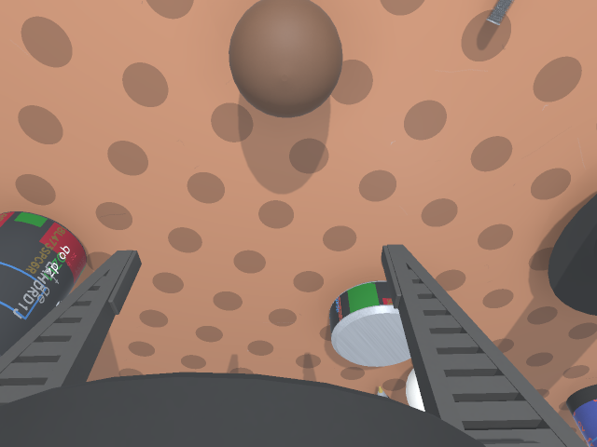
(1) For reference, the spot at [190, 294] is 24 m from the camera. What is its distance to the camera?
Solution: That 24 m doesn't fit this picture. I'd estimate 0.348 m.
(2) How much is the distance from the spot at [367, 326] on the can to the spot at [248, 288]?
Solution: 0.107 m.
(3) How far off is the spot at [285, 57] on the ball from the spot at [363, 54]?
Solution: 0.071 m.
